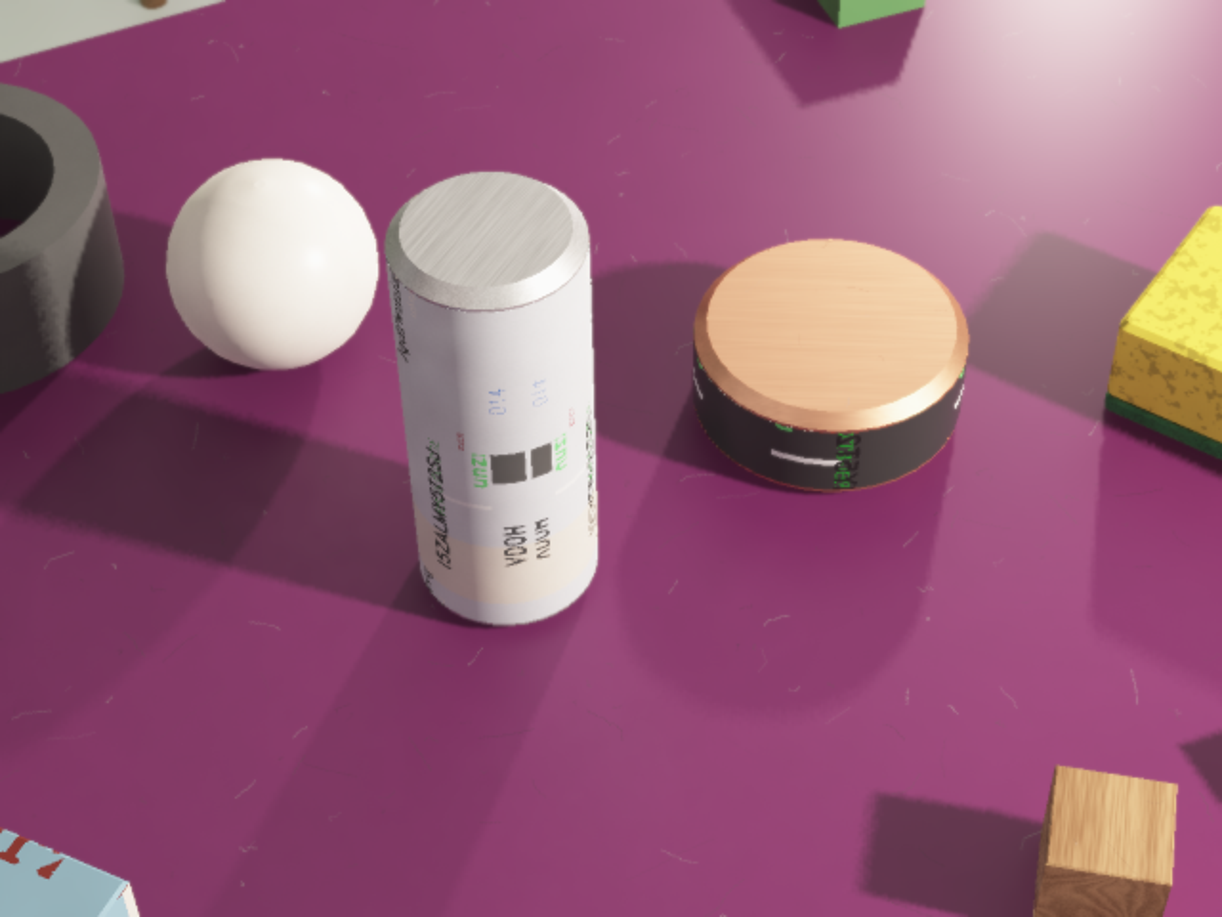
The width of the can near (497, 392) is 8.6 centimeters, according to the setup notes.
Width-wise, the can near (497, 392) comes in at 8.6 centimeters.
